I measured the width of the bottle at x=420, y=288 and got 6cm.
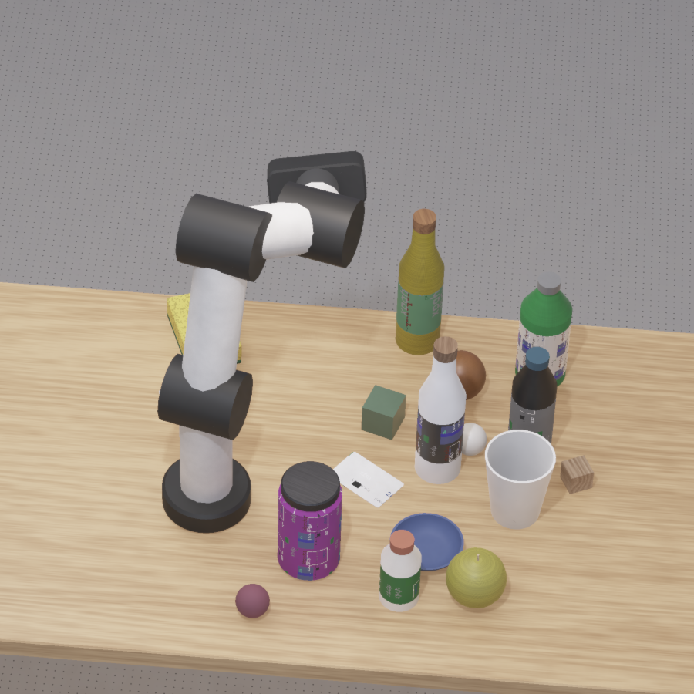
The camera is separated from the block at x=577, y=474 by 434cm.
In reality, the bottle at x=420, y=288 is 6cm wide.
